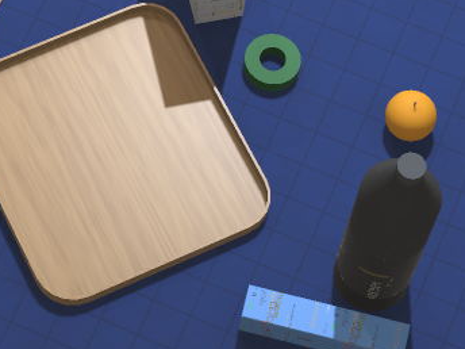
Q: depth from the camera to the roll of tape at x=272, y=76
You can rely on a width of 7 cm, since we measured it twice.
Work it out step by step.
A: Physical size = 7.0 cm (from the question)
Edges: (243, 62), (300, 62)
Size in pixels = 300 − 243 = 57 px
Focal length ≈ 2210 px
Depth = focal length × physical size ÷ size in pixels = 2210 × 7.0 ÷ 57 = 271.4 cm
